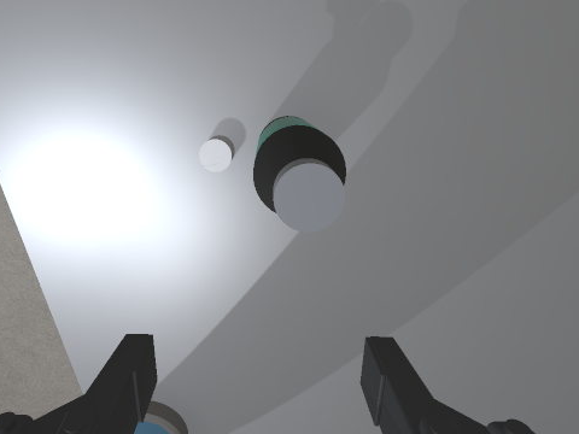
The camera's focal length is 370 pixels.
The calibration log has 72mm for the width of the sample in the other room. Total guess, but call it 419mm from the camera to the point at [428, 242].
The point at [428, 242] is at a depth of 349mm.
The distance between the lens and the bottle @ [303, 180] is 156mm.
